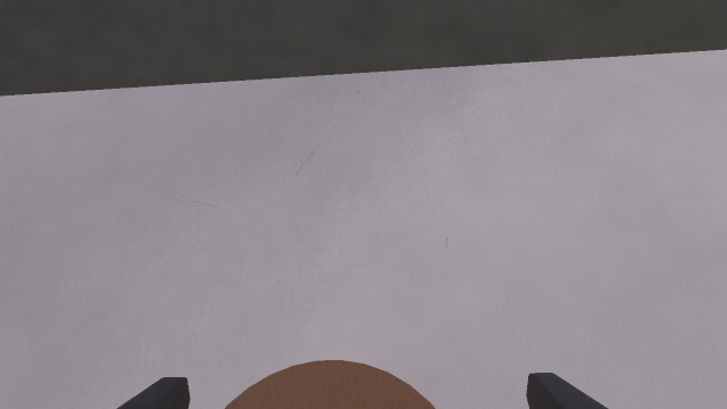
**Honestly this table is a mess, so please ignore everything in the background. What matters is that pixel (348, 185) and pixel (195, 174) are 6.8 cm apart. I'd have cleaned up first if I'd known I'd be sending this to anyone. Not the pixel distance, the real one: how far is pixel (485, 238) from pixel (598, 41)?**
approx. 52.9 cm

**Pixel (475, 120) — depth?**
approx. 21.5 cm

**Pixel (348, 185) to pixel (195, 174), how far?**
6.8 cm

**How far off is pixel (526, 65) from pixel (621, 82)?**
approx. 3.5 cm

